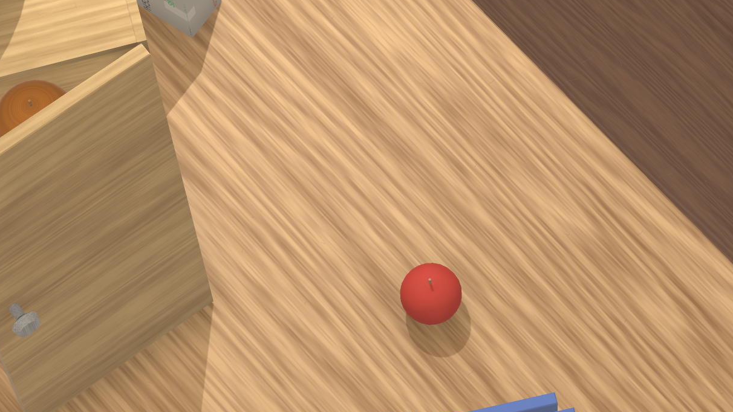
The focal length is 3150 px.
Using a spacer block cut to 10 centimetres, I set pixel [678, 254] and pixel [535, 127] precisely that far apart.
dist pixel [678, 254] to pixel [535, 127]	10 centimetres
